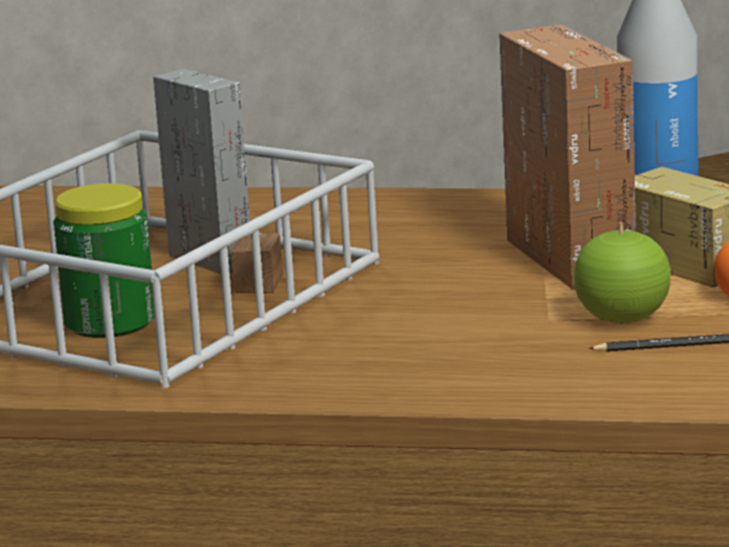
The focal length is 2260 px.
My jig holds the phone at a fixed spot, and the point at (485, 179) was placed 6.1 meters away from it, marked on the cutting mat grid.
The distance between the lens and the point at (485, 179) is 6.1 meters.
